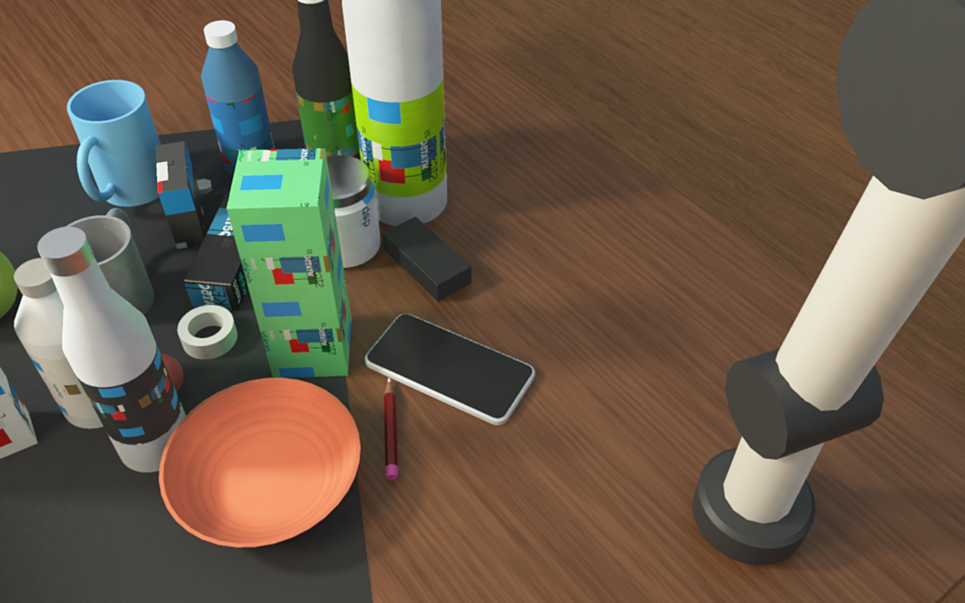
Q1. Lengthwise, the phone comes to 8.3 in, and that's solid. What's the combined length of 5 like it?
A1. That would be 41.5 in.

